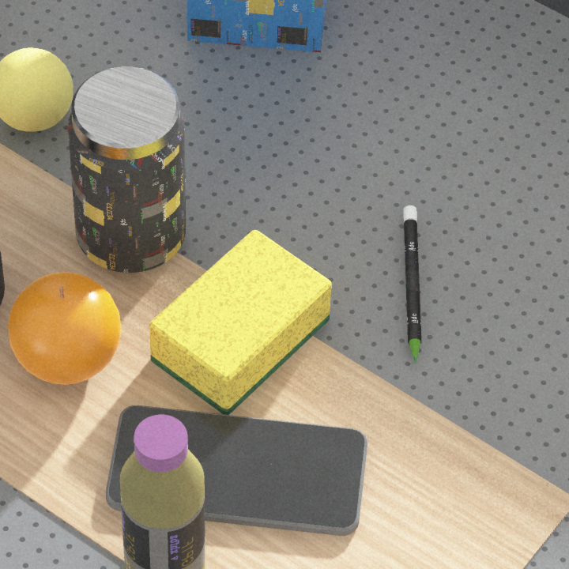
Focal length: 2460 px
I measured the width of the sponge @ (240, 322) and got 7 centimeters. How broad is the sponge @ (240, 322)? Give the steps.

Actual size = 7.0 cm, as given
There's nothing to calculate: the width is 7.0 cm.
